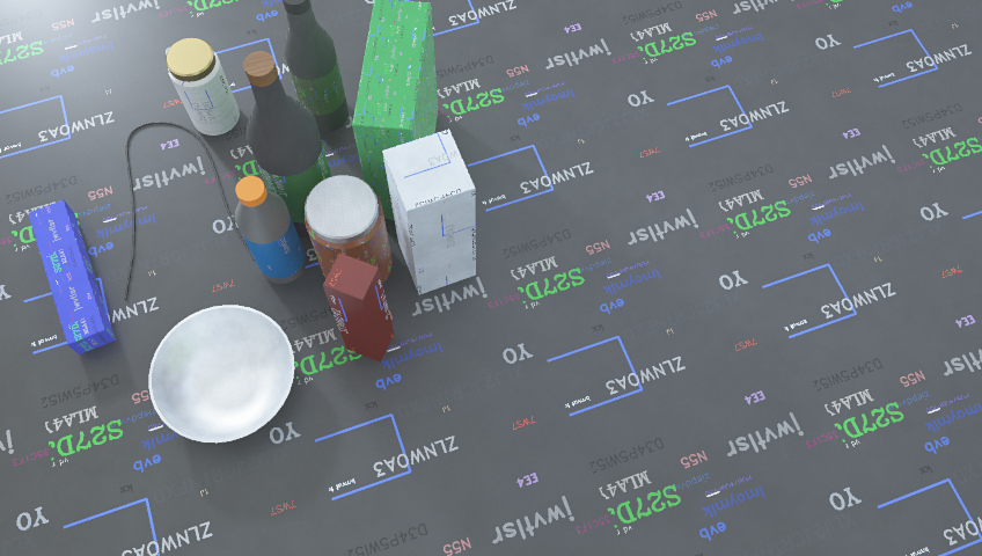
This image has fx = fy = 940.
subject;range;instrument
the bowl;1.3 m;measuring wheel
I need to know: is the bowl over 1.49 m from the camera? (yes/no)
No.
